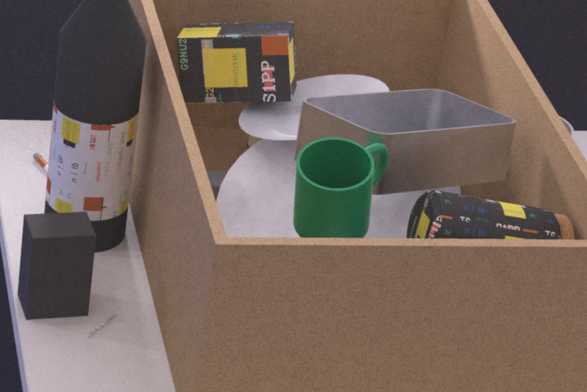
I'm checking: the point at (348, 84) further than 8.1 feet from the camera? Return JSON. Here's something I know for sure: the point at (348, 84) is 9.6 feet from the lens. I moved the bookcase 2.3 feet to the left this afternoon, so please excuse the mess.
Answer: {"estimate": true}
